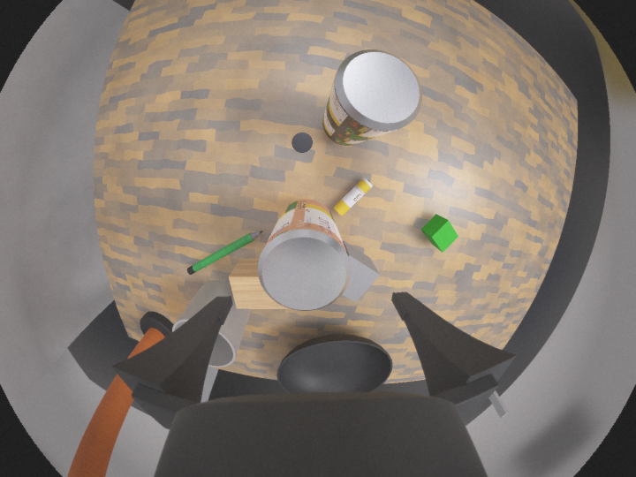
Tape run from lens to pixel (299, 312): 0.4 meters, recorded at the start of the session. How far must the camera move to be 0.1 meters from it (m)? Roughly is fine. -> 0.3 meters
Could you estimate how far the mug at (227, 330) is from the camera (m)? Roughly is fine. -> 0.28 meters
